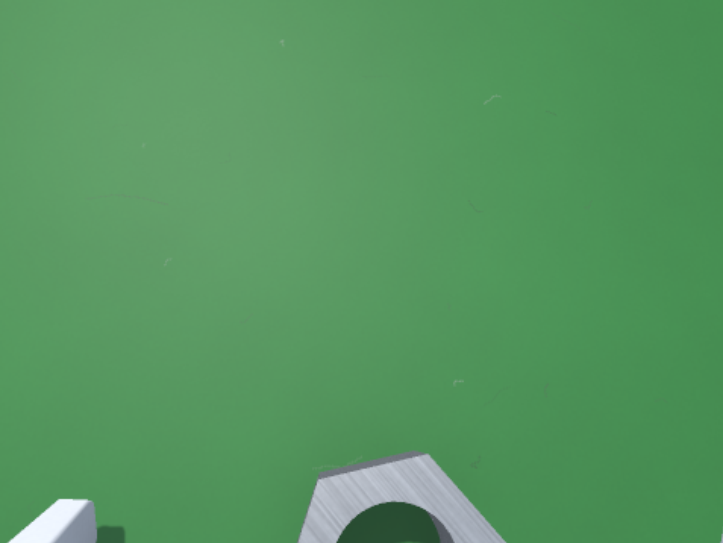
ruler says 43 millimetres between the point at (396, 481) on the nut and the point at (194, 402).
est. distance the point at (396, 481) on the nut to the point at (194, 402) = 43 millimetres.
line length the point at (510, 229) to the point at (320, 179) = 43 millimetres.
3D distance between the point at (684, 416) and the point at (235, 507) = 90 millimetres.
